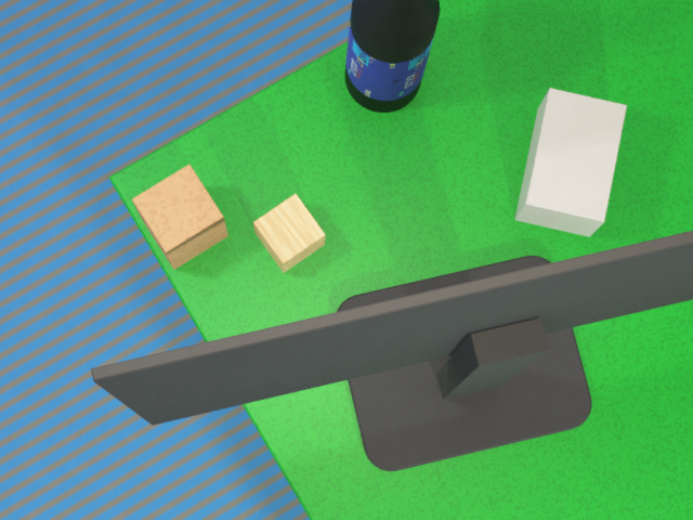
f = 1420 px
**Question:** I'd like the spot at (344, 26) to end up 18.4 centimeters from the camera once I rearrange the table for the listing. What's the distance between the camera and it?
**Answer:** The camera is 205.4 centimeters from the spot at (344, 26).

